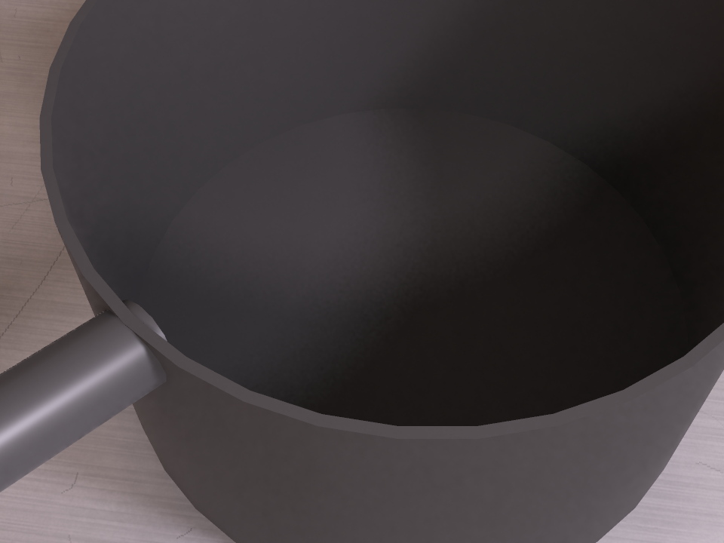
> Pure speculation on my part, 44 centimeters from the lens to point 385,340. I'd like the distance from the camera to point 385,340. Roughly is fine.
about 39 centimeters
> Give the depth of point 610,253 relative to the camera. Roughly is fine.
about 41 centimeters
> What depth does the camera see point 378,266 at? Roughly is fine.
about 41 centimeters
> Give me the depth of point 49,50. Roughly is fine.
about 47 centimeters
